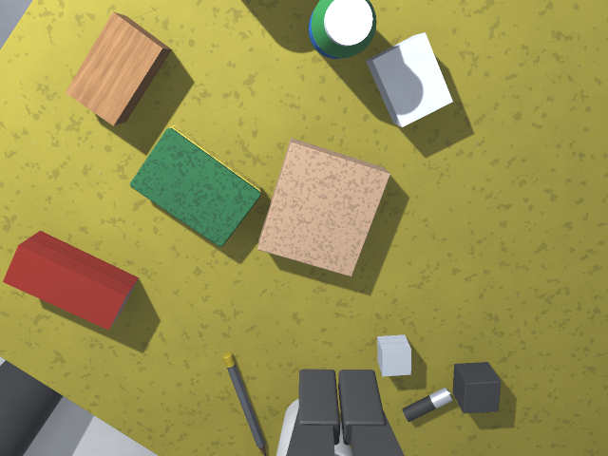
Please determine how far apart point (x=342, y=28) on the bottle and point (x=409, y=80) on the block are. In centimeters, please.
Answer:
8.8 cm
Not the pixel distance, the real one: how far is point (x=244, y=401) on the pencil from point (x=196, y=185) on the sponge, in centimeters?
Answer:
22.6 cm
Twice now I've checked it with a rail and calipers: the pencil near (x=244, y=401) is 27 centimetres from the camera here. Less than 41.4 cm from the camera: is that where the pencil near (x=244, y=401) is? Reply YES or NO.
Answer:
YES
